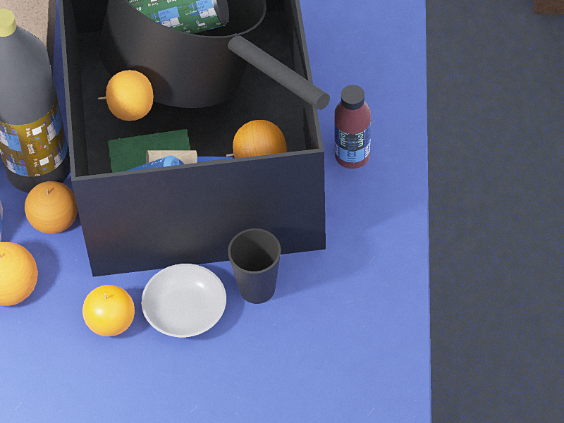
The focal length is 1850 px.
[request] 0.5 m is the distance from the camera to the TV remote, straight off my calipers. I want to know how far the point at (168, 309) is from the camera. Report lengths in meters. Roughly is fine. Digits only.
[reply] 2.3
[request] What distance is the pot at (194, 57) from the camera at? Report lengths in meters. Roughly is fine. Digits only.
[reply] 2.3
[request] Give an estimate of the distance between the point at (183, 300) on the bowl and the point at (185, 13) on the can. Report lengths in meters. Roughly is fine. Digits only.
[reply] 0.4
